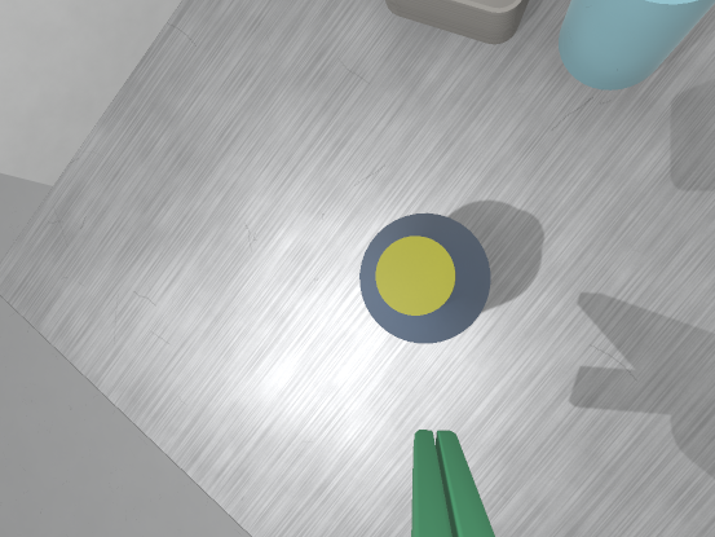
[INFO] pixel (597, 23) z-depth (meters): 0.261
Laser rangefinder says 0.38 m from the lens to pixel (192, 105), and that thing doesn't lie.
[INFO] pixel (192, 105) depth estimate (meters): 0.38
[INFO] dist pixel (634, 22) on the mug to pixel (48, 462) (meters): 1.314
